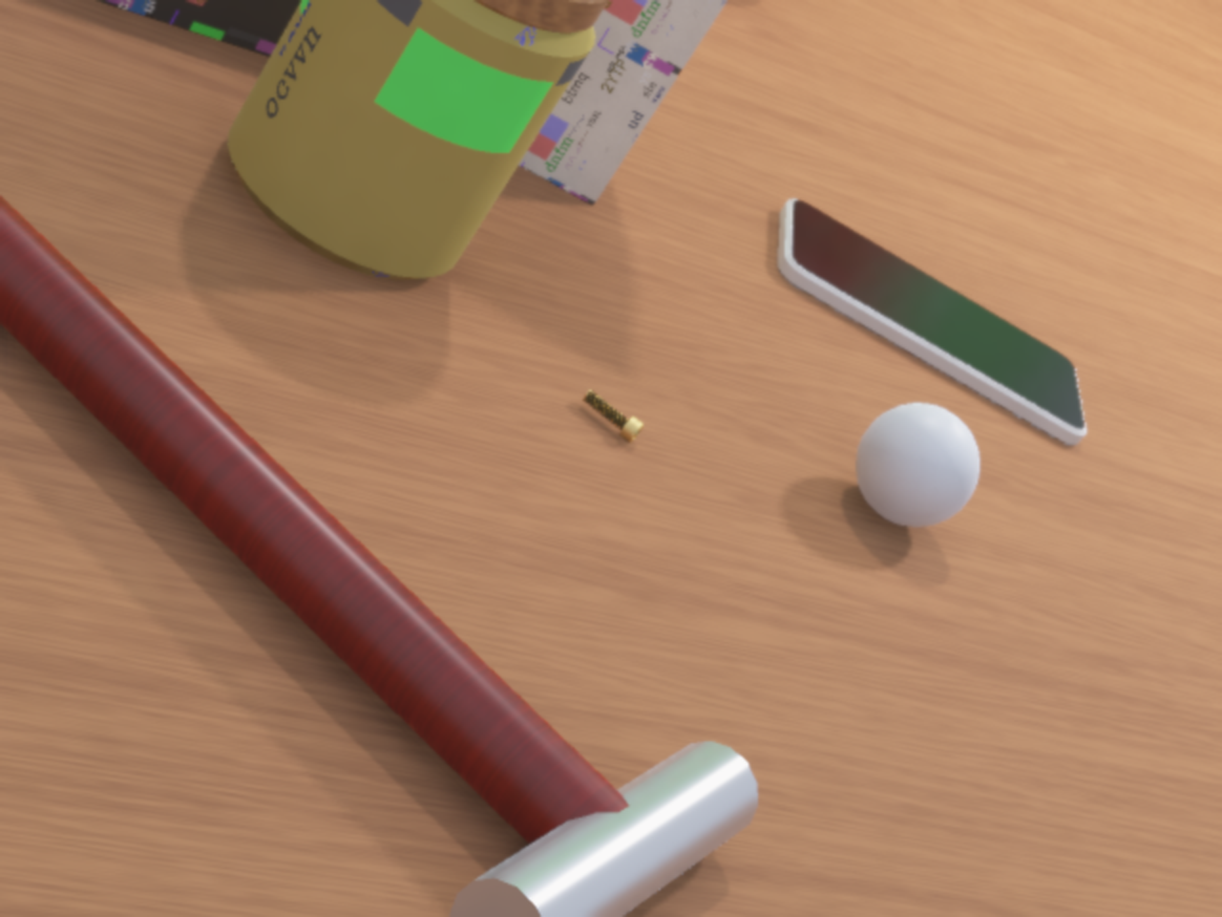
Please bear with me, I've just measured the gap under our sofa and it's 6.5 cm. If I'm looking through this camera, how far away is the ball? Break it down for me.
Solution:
Physical size ≈ 4.2 cm
Opposite edges: (874, 422), (962, 510)
Apparent size = √((962 − 874)² + (510 − 422)²) = 124 px
Focal length ≈ 2600 px
Distance from the camera = focal length × physical size / apparent size = 2600 × 4.2 / 124 = 88.1 cm
